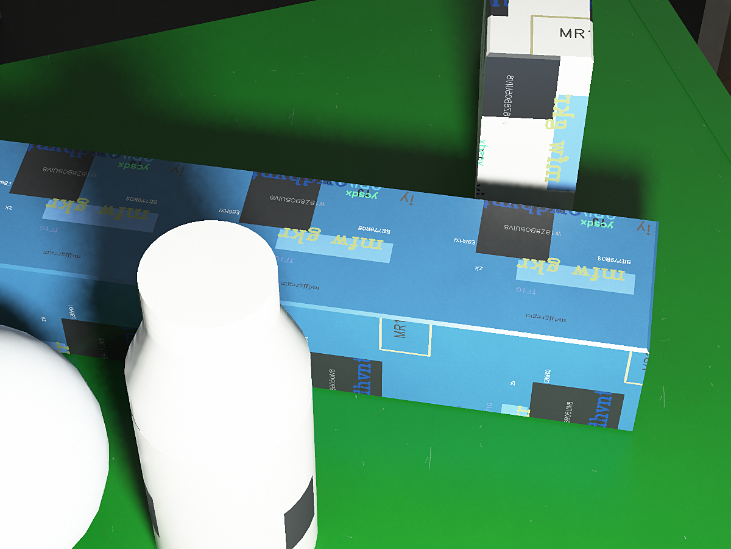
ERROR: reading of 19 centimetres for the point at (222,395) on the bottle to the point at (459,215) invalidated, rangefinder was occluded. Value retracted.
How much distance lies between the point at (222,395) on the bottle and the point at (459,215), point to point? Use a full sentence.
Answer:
The 3D distance between the point at (222,395) on the bottle and the point at (459,215) comes to 12 centimetres.
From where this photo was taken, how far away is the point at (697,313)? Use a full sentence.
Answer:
Measured from the camera, the point at (697,313) is 48 centimetres away.
